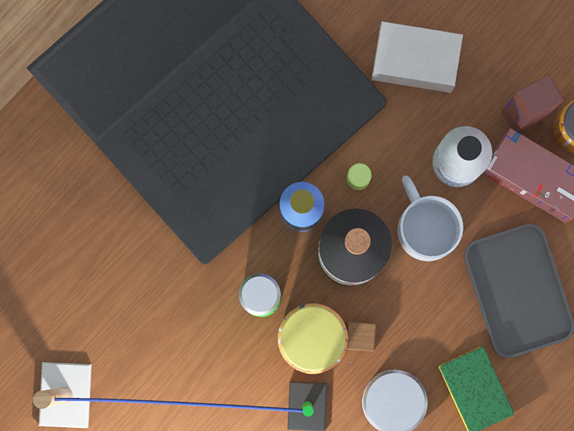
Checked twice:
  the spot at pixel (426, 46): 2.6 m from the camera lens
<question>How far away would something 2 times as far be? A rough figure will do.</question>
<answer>5.2 m.</answer>
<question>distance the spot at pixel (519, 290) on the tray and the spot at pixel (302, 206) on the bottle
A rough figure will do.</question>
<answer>Roughly 0.3 m.</answer>
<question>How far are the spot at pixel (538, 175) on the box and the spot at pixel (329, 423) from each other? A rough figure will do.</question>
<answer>Roughly 0.4 m.</answer>
